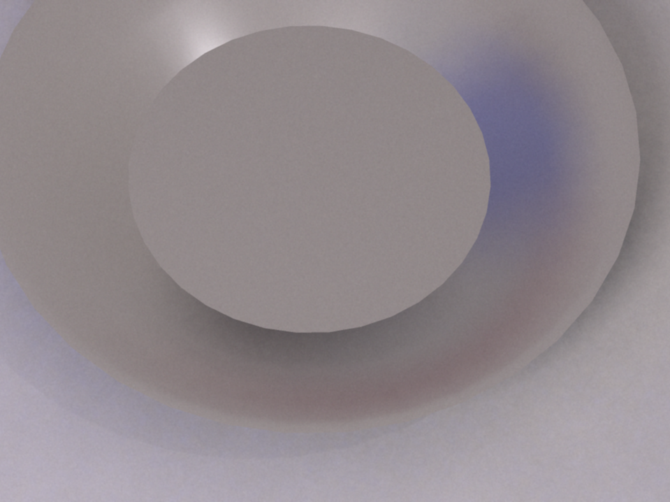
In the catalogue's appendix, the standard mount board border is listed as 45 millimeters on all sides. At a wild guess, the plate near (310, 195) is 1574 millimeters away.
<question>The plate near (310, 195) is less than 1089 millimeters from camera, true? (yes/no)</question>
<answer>Yes</answer>
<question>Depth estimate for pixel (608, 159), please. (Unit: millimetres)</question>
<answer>About 704 millimeters</answer>
